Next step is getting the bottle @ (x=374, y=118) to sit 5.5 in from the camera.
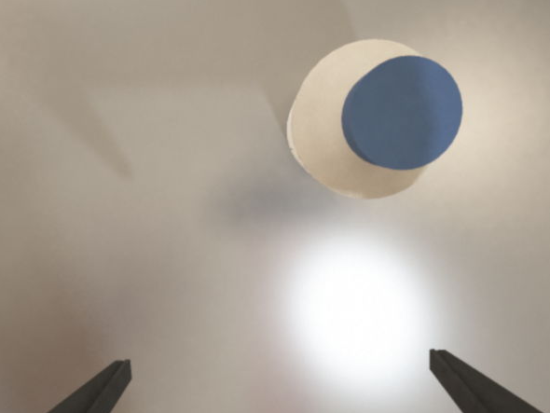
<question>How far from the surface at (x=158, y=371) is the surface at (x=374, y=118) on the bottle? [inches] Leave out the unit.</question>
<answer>9</answer>
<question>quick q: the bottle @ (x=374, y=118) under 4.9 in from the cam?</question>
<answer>Yep.</answer>
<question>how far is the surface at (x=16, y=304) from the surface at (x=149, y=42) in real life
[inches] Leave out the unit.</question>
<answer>7.5</answer>
